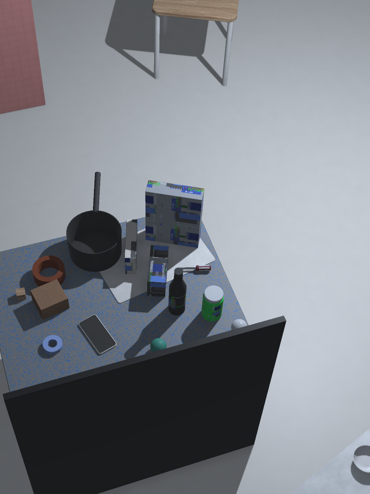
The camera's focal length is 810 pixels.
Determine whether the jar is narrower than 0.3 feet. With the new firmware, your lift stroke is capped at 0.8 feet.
yes
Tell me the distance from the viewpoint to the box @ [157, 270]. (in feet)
9.4
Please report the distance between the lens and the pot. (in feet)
10
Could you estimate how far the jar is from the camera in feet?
9
